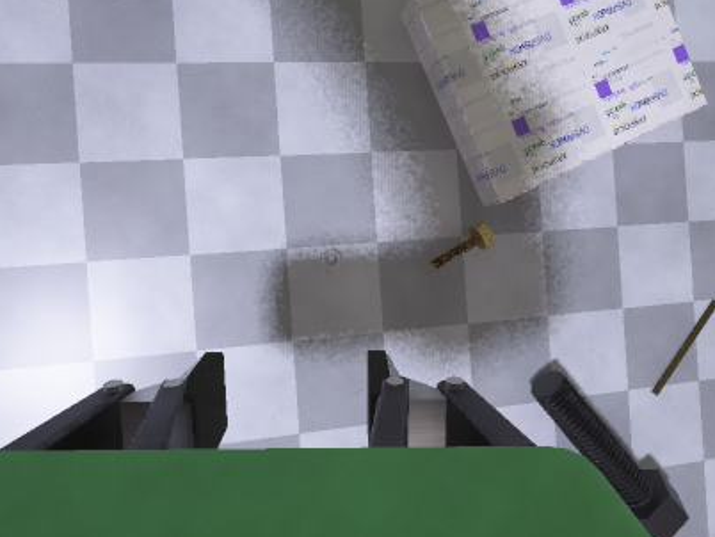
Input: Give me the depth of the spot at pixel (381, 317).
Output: 269 millimetres
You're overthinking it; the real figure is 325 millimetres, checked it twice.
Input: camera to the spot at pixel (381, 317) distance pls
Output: 325 millimetres
